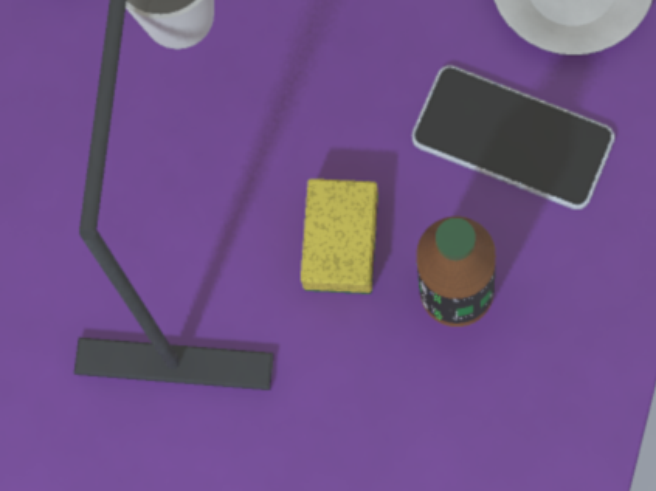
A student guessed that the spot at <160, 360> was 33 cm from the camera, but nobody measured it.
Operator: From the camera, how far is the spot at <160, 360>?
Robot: About 189 cm.
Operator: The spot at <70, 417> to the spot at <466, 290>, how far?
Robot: About 35 cm.
